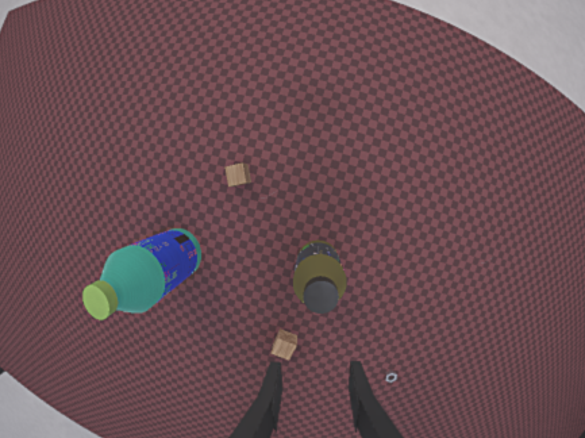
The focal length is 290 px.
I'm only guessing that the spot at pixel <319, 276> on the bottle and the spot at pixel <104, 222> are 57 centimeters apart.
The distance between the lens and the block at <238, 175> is 32 centimeters.
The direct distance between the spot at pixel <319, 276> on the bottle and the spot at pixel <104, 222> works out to 33 centimeters.
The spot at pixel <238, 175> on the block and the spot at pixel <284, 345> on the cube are 22 centimeters apart.
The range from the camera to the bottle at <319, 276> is 25 centimeters.
